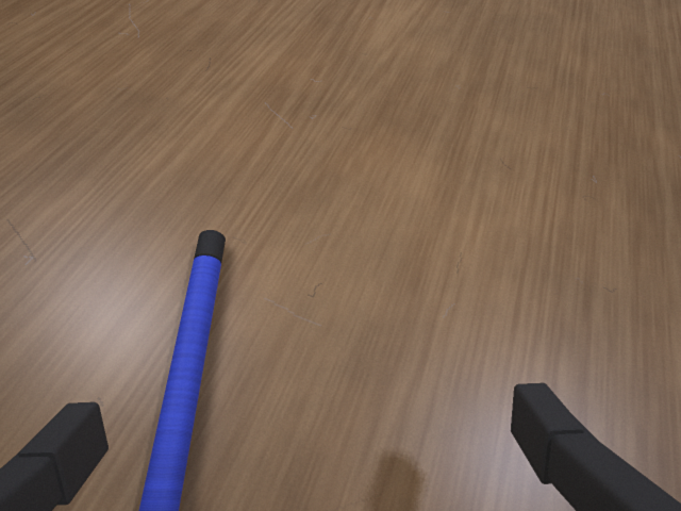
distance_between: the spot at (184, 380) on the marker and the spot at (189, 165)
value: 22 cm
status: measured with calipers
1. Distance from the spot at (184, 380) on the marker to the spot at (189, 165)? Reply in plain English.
Using the given value, 22 cm.
